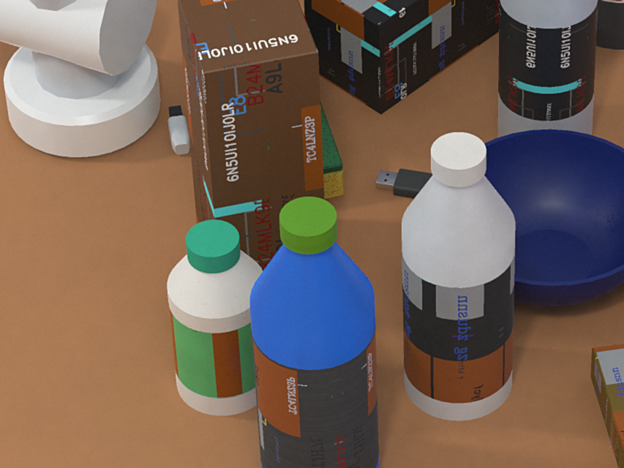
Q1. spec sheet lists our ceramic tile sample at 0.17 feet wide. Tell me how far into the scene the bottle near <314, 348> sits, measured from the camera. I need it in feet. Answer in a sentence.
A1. The range from the camera to the bottle near <314, 348> is 5 feet.

